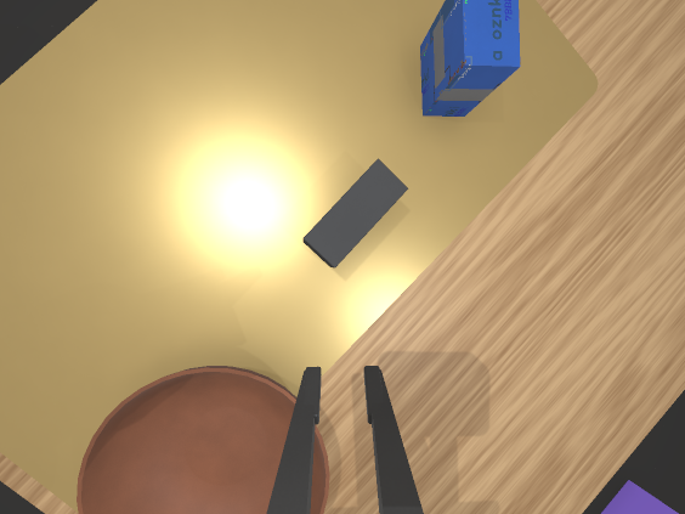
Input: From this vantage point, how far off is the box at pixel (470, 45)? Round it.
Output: 9 inches
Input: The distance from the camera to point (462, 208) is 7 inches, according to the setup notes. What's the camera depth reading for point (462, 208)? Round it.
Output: 7 inches
